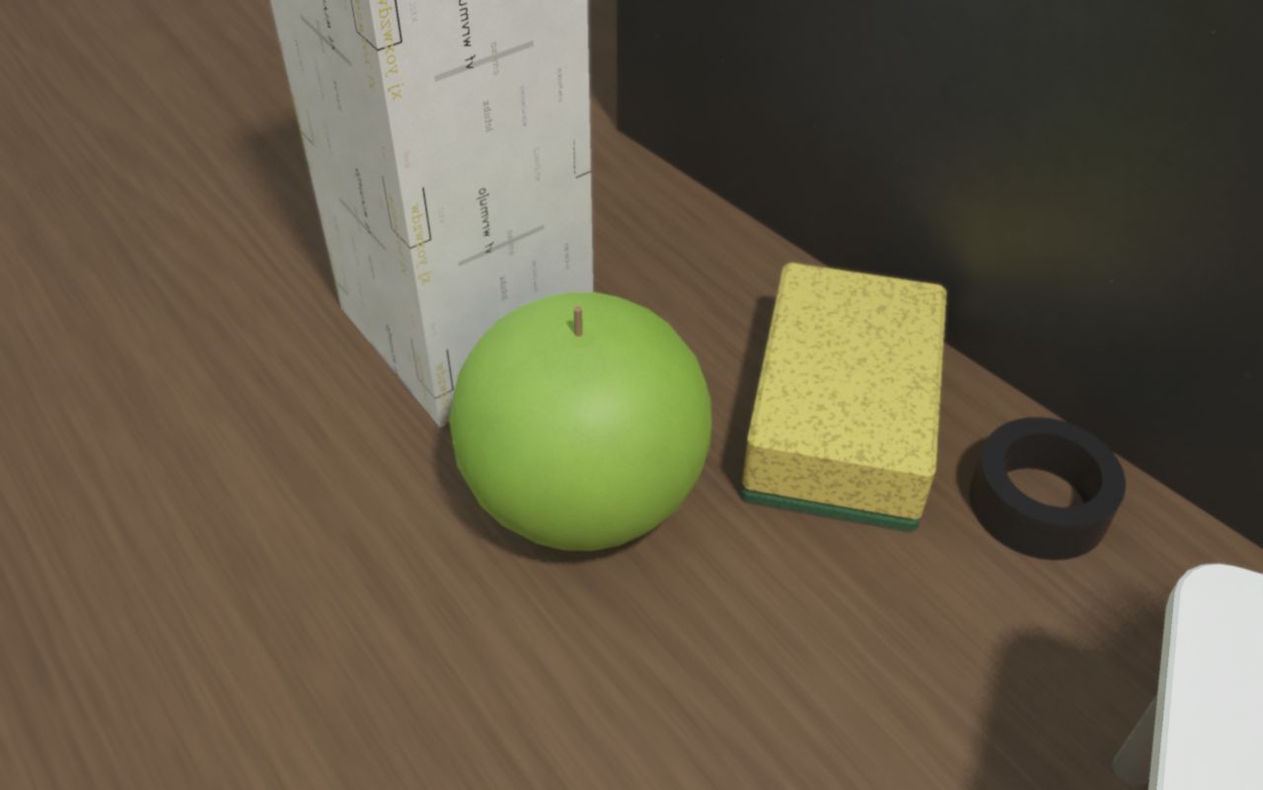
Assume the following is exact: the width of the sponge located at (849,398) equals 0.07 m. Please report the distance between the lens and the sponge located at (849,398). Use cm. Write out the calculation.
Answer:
True size = 7.0 cm, as given
Opposite edges: (760, 378), (938, 410)
Size in pixels = √((938 - 760)² + (410 - 378)²) = 181 px
Focal length ≈ 1180 px
Distance = focal length × true size / size in pixels = 1180 × 7.0 / 181 = 45.6 cm
